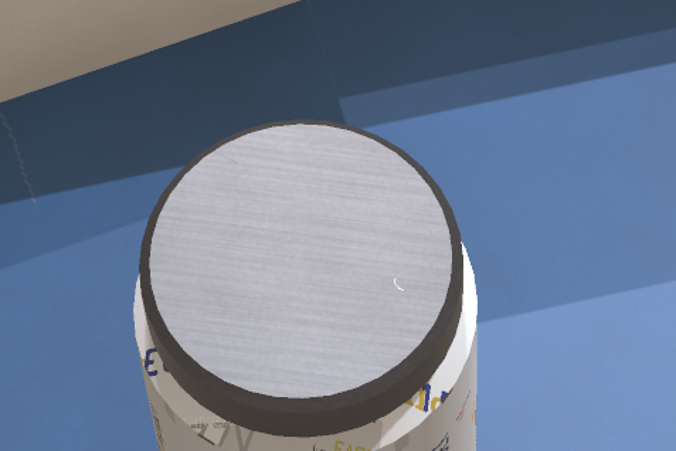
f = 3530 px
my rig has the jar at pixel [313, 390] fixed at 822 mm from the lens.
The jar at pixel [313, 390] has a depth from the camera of 822 mm.
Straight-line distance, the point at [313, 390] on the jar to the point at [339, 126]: 70 mm.
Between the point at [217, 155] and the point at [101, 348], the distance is 196 mm.
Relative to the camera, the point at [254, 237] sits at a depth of 840 mm.
